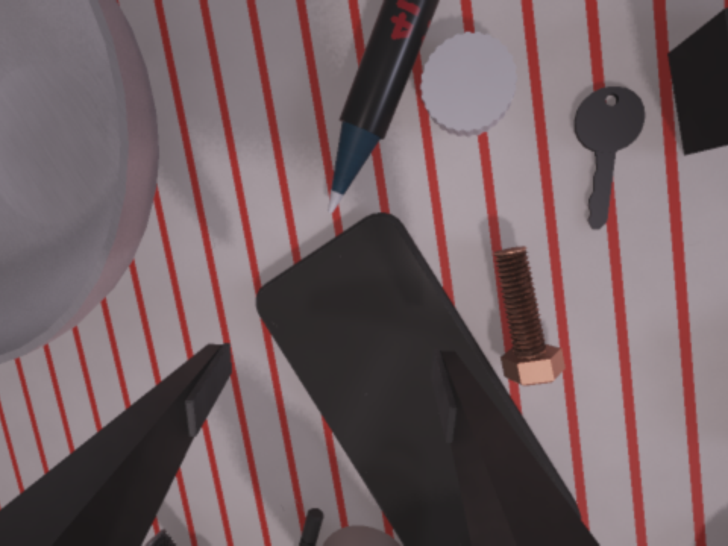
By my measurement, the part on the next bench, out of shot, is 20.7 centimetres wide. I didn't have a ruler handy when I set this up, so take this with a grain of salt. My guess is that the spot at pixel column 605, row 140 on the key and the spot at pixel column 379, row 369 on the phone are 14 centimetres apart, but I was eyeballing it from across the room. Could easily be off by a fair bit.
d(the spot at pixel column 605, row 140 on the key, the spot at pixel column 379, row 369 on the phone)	11.6 centimetres
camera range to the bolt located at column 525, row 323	15.1 centimetres
